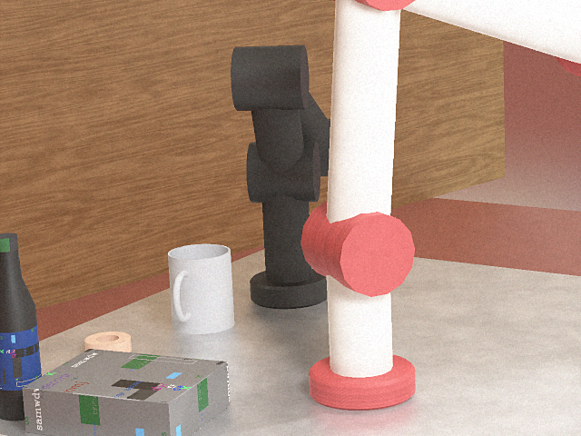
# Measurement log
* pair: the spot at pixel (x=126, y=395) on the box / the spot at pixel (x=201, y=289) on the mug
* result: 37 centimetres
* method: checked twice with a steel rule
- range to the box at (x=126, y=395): 168 centimetres
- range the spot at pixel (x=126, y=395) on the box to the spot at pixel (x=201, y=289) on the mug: 37 centimetres
